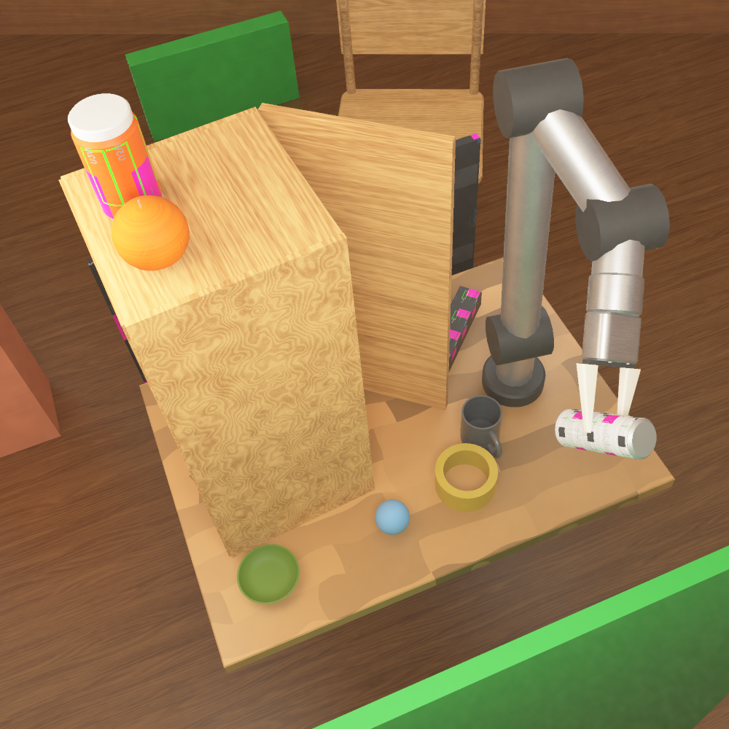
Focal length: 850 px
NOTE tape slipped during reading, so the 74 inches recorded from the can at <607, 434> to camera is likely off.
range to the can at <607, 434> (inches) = 43
